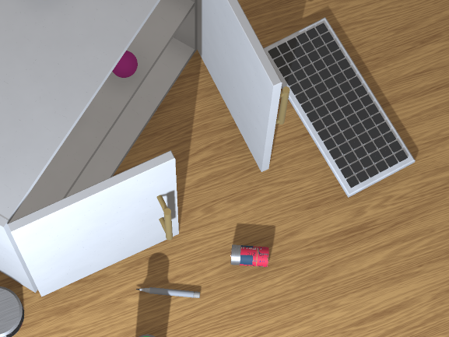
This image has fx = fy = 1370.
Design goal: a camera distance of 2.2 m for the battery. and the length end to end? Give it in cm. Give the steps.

Depth ~ 224.3 cm
Edges: (230, 254), (267, 257)
Apparent size = sqrt((267 - 230)**2 + (257 - 254)**2) = 37 px
Real size = depth * apparent size / focal length = 224.3 * 37 / 1370 = 6.1 cm
